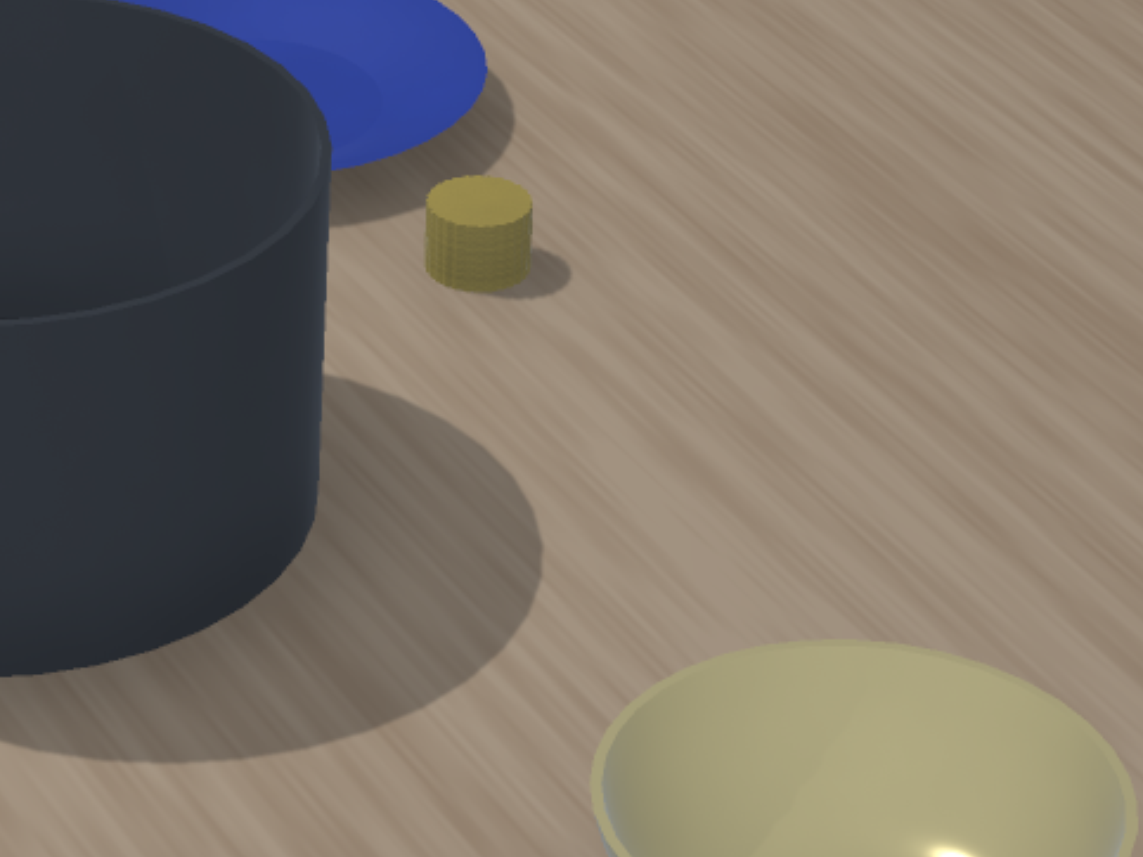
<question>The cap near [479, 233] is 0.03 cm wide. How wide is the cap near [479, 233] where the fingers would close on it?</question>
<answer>0.03 cm can't be right. It looks like about 0.03m.</answer>
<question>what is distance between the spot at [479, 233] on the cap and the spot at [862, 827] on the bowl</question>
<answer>About 0.31m.</answer>
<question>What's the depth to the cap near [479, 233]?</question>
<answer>Close to 1.51m.</answer>
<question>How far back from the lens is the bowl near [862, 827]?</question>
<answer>I'd estimate 1.27m.</answer>
